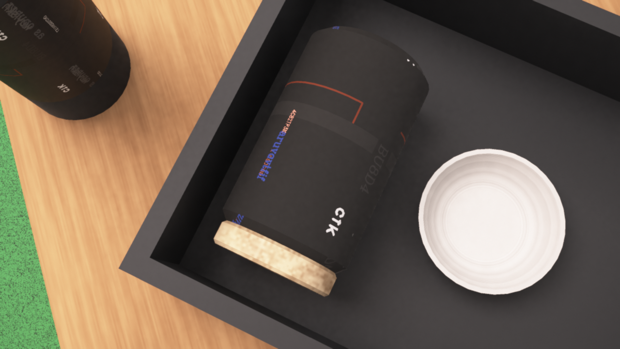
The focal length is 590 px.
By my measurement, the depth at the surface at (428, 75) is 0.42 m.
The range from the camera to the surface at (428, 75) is 0.42 m.
